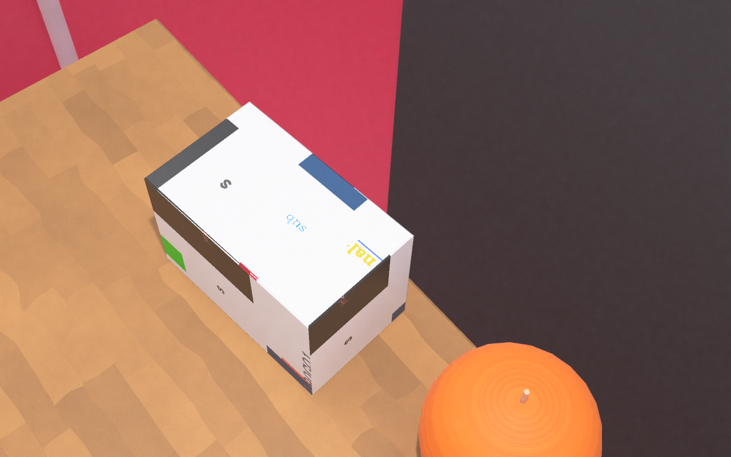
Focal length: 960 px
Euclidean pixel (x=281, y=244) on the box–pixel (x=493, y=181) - 46.1 cm.
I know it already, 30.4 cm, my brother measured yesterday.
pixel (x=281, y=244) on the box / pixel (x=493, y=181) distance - 30.4 cm.
